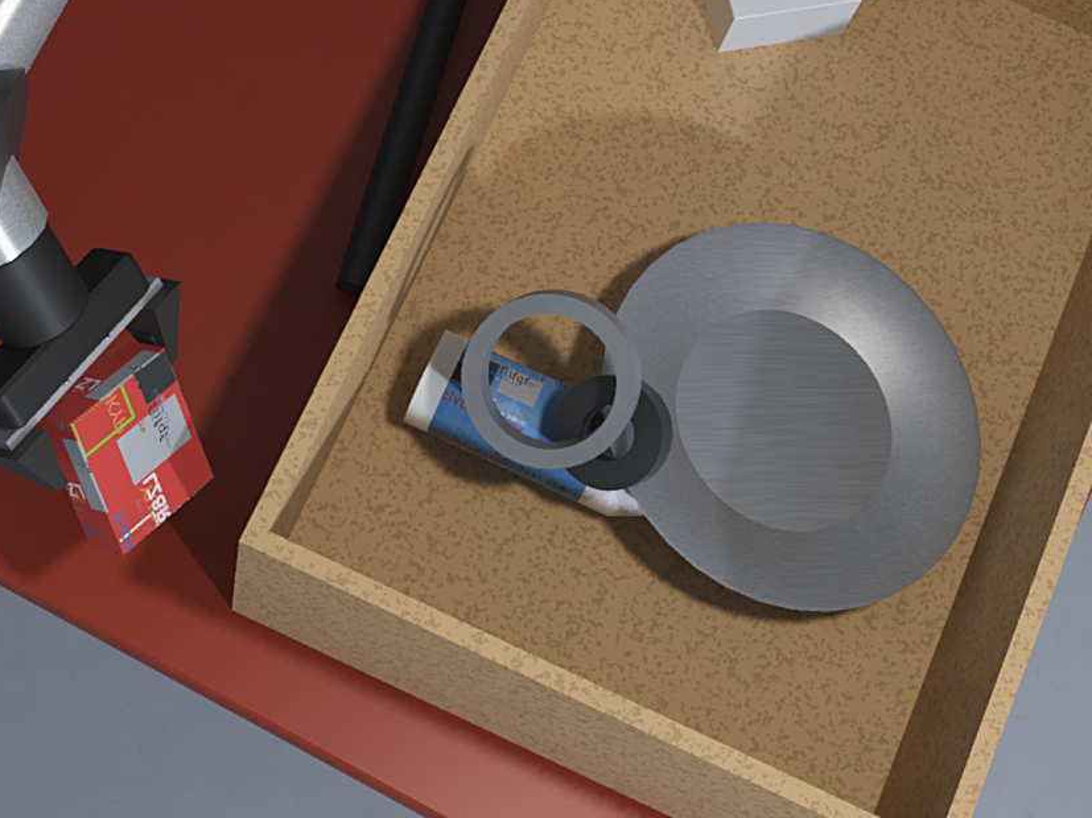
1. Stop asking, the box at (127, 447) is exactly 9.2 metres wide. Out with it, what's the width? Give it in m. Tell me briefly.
9.2 metres can't be right. It looks like about 0.08 metres.
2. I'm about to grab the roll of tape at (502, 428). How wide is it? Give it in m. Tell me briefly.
0.1 metres, roughly.
